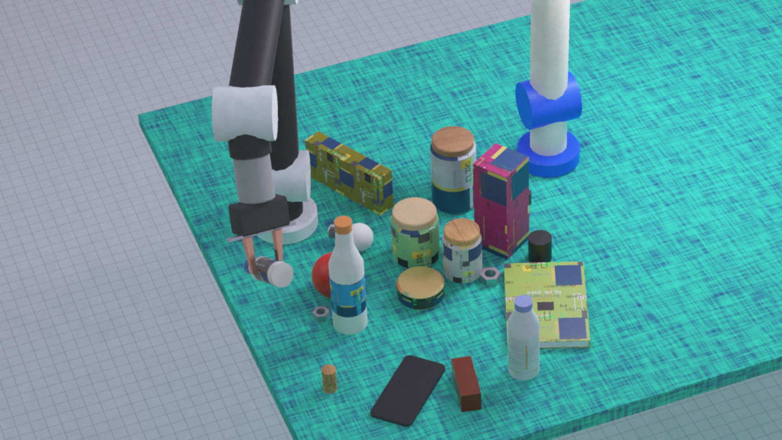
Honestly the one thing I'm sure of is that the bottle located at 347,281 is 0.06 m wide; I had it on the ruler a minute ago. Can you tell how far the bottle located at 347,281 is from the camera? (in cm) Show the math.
Real size ≈ 6.0 cm (as stated)
Endpoints: (329, 276), (363, 273)
Size in pixels = √((363 − 329)² + (276 − 273)²) = 34 px
Focal length ≈ 2250 px
Depth = focal length × real size ÷ size in pixels = 2250 × 6.0 ÷ 34 = 397.1 cm
